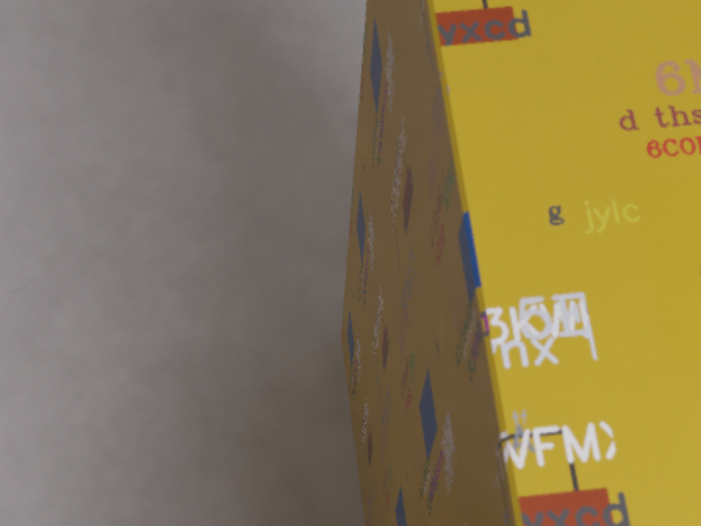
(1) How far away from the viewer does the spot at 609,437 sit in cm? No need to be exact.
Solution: 21 centimeters
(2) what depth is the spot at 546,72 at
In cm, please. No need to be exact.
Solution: 24 centimeters
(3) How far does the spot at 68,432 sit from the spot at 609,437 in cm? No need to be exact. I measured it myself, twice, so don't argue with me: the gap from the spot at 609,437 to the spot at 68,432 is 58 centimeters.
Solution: 58 centimeters
